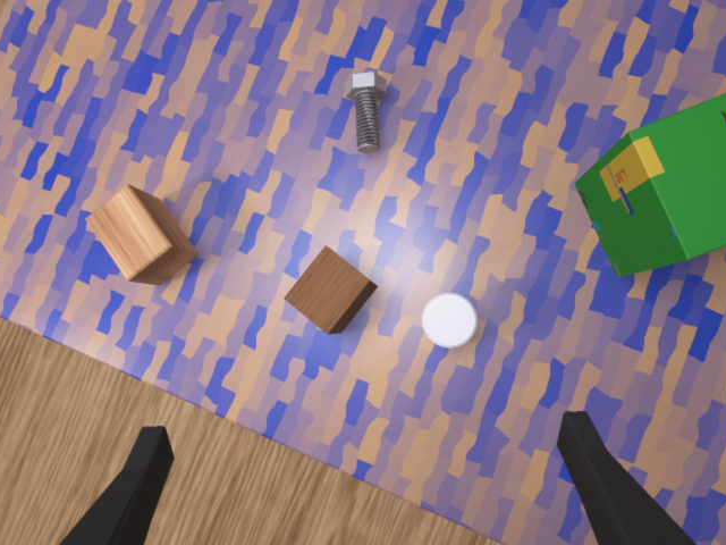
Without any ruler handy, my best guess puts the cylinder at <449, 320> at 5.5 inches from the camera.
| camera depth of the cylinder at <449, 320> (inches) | 12.6 |
